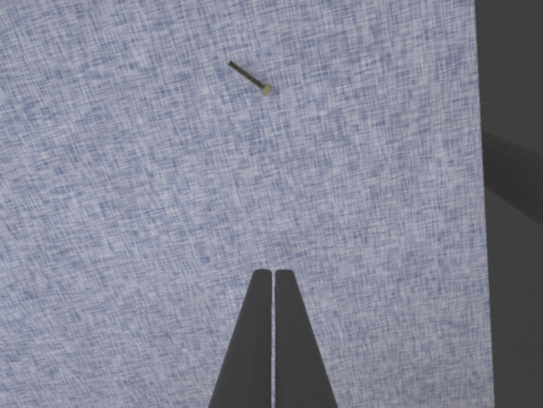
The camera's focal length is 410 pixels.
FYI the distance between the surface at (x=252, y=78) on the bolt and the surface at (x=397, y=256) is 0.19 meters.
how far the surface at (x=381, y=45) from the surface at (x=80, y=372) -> About 0.392 meters
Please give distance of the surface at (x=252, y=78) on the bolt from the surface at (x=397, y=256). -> 0.19 meters
